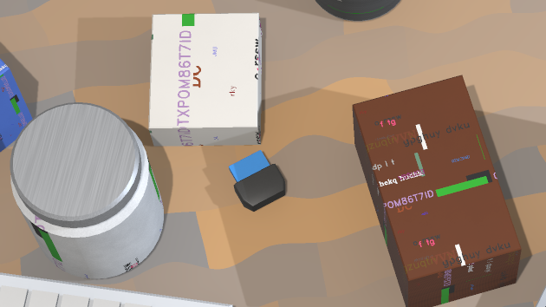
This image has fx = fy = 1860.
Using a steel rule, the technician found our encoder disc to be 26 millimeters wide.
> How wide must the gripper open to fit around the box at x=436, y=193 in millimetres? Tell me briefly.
Somewhere near 76 millimetres.
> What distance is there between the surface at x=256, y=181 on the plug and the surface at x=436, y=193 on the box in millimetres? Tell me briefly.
About 124 millimetres, straight-line.
